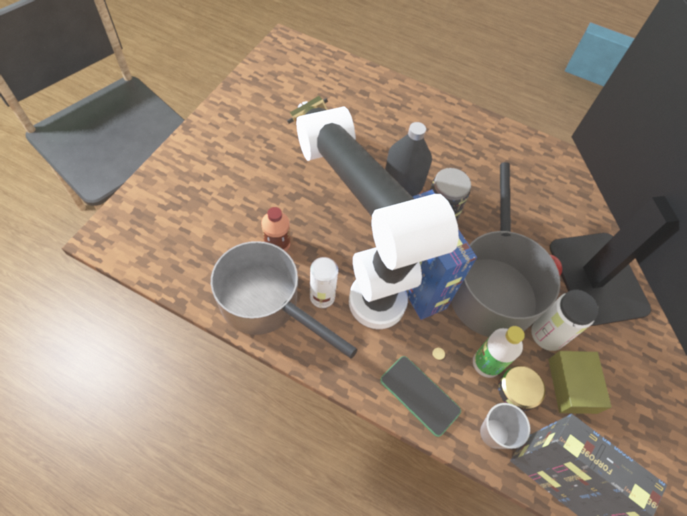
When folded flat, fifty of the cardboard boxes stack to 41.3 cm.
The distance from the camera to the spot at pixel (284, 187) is 124.5 cm.
